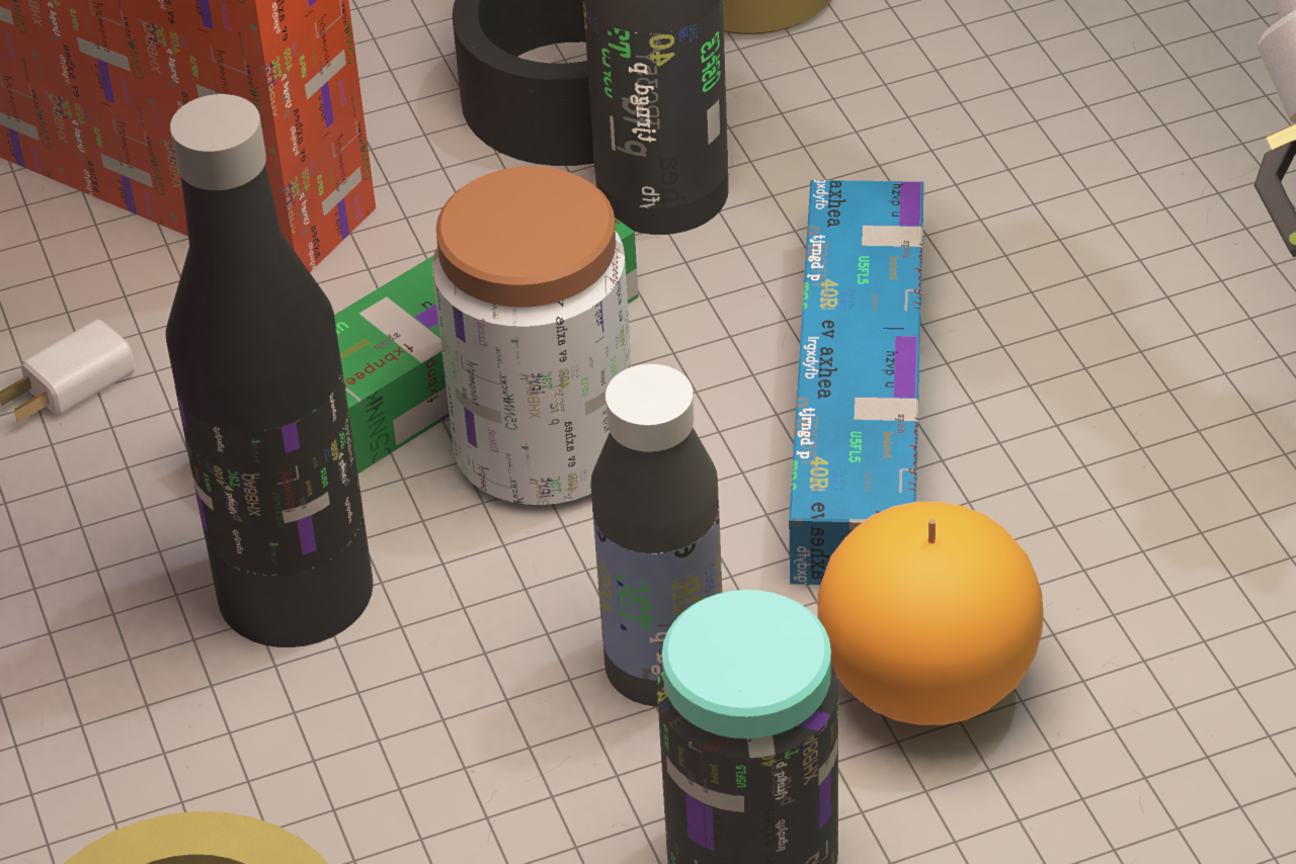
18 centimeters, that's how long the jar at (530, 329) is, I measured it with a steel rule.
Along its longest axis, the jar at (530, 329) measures 18 centimeters.
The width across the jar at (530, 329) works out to 9.6 centimeters.
